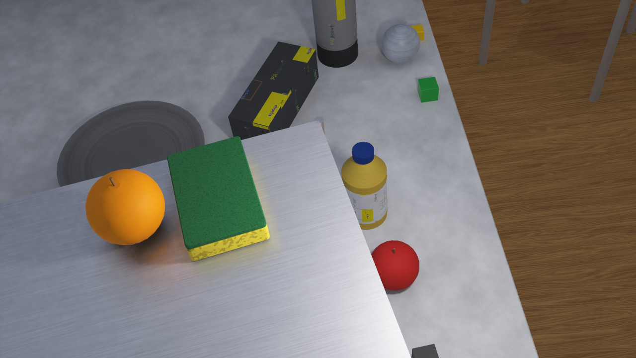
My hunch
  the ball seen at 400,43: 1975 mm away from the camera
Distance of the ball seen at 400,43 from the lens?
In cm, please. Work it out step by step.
True size ≈ 6.8 cm
Endpoints: (381, 43), (420, 43)
Size in pixels = 420 - 381 = 39 px
Focal length ≈ 660 px
Depth = focal length × true size / size in pixels = 660 × 6.8 / 39 = 115.1 cm
